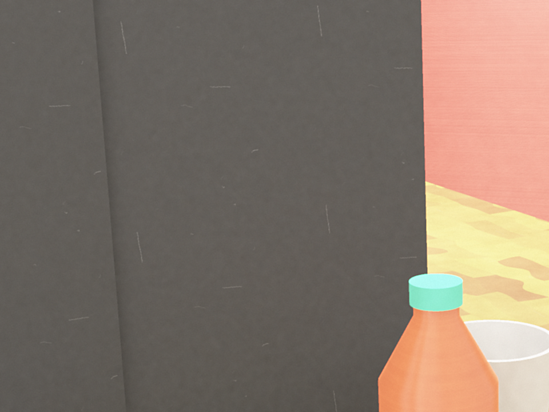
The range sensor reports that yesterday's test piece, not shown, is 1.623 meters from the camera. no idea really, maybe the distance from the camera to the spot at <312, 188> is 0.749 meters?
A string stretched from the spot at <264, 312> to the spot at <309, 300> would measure 0.033 meters.
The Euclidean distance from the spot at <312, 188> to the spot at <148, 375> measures 0.161 meters.
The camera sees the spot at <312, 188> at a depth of 0.808 meters.
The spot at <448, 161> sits 4.076 meters from the camera.
